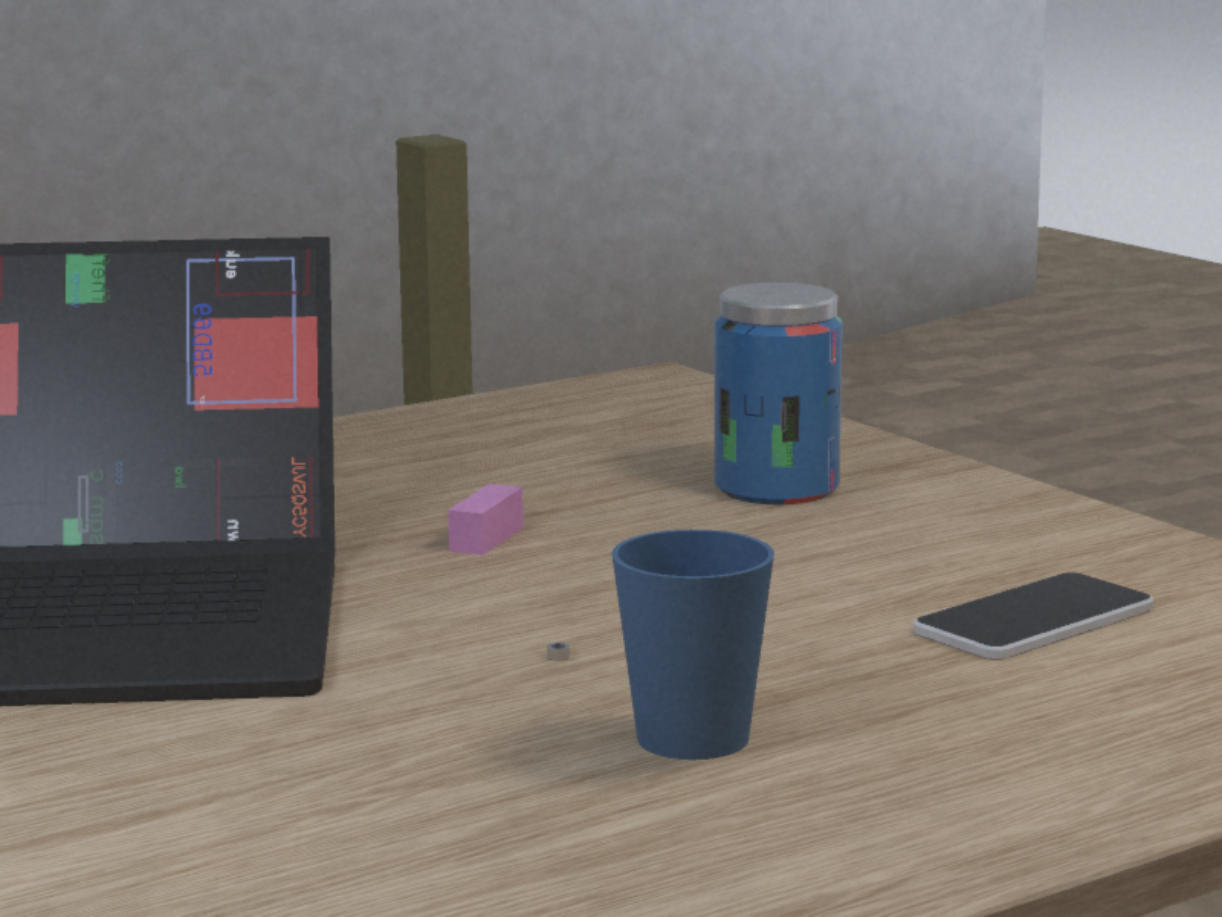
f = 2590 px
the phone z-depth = 1.53 meters
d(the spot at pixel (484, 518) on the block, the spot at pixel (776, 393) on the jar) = 0.23 meters
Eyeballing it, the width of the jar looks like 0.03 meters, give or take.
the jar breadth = 0.09 meters
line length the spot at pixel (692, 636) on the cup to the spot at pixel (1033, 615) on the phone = 0.3 meters
